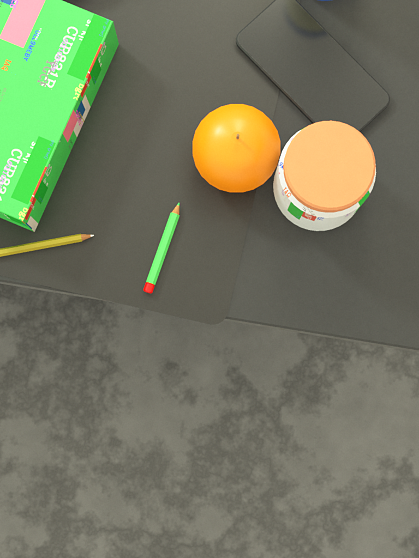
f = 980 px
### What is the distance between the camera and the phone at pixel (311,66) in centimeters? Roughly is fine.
About 95 centimetres.

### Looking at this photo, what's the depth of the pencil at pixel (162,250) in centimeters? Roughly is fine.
About 93 centimetres.

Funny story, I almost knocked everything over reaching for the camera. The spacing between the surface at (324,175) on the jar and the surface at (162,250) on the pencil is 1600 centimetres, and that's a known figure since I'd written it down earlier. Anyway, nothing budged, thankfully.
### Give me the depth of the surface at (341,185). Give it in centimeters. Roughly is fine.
About 85 centimetres.

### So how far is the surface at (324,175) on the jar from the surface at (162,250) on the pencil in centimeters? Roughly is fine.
About 18 centimetres, going by the photo. Is 1600 centimetres a typo?

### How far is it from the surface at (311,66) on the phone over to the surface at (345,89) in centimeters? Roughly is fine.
About 4 centimetres.

